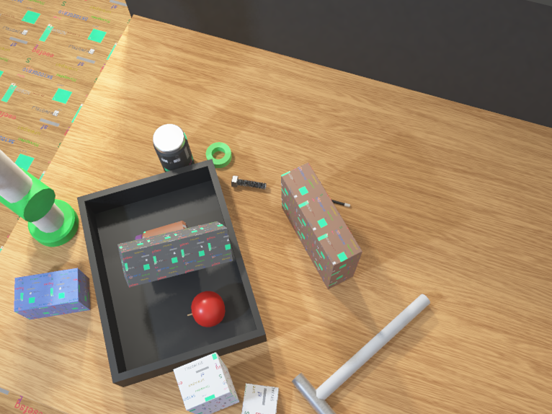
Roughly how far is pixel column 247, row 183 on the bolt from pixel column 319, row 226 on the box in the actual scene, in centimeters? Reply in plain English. roughly 26.7 centimeters
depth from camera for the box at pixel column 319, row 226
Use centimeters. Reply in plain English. About 109.4 centimeters from the camera.
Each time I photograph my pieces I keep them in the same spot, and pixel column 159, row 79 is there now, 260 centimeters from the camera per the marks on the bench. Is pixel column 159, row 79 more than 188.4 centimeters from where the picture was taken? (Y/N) Y
